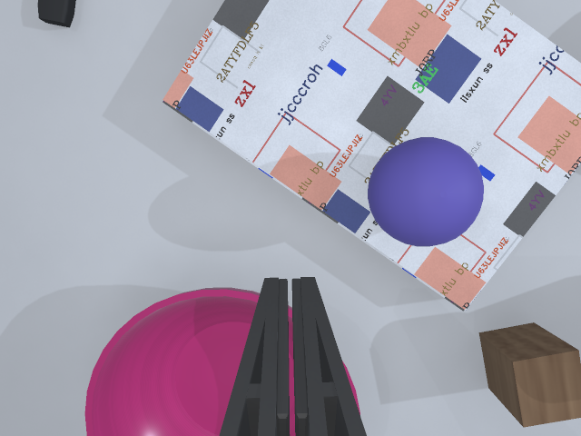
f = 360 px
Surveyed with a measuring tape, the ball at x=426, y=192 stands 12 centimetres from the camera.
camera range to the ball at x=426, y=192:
12 centimetres
